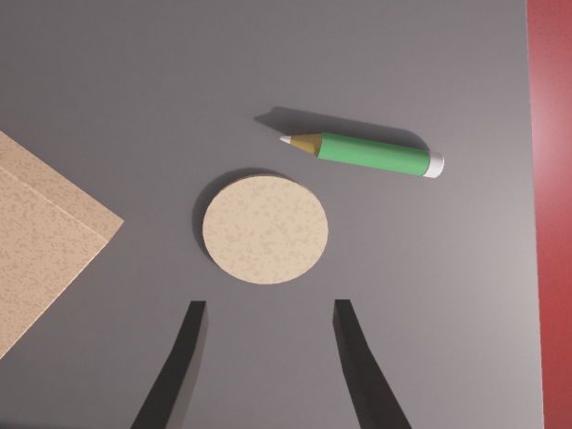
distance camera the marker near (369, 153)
216 millimeters, roughly.
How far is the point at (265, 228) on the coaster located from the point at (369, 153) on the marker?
The distance is about 86 millimeters.
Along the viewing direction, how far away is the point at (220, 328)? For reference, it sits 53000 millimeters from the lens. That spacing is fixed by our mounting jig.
About 298 millimeters, going by the photo. Is 53000 millimeters a typo?
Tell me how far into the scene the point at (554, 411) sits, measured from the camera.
Close to 1719 millimeters.
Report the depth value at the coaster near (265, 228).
251 millimeters from the camera.
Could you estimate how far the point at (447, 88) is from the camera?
Roughly 215 millimeters.
